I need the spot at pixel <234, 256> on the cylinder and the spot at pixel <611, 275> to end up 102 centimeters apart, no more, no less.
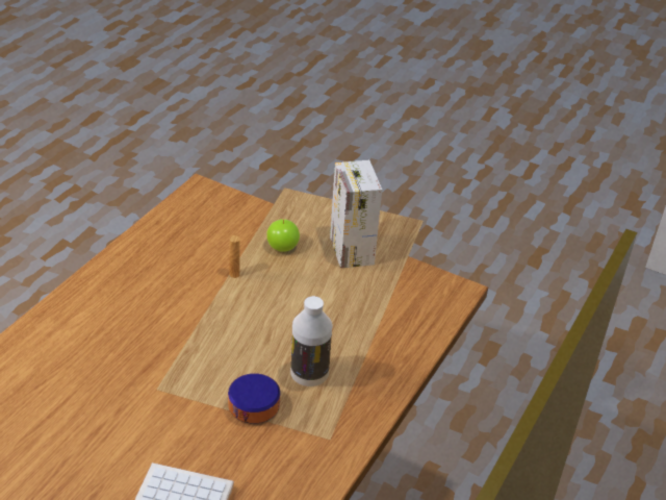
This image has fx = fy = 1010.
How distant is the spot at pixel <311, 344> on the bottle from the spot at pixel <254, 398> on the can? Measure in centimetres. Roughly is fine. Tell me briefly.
Straight line: 13 centimeters.
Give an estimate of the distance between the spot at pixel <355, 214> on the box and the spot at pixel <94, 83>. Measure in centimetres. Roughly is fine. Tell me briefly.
They're about 212 centimeters apart.
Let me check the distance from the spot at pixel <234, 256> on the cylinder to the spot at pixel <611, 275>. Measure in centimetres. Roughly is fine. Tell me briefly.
Approximately 68 centimeters.
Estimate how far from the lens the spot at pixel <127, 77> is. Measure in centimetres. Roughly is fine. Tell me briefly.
Approximately 373 centimeters.
